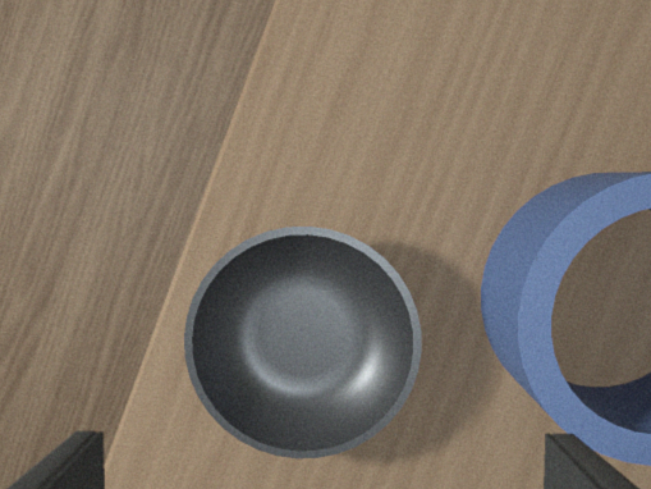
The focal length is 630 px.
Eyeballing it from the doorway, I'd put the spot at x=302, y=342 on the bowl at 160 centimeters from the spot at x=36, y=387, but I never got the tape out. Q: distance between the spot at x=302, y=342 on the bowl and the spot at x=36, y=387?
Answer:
88.7 centimeters
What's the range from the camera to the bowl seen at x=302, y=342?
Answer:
25.2 centimeters
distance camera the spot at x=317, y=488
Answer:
26.3 centimeters
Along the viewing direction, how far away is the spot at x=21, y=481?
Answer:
10.1 centimeters
